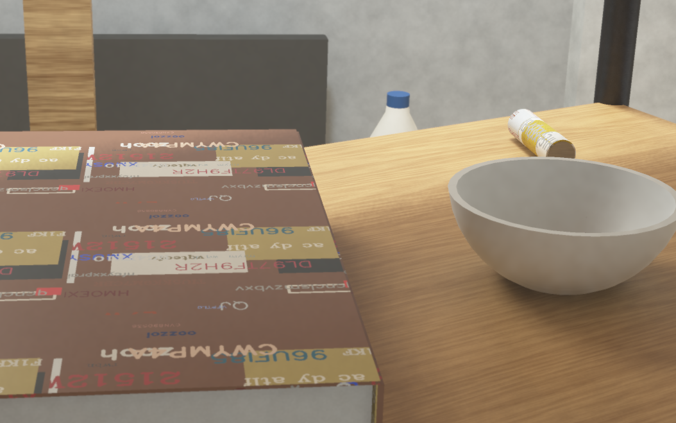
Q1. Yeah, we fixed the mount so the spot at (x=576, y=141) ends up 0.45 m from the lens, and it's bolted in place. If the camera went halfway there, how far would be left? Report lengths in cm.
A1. 22.5 cm

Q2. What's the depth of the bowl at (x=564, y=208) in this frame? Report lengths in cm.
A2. ~35.5 cm

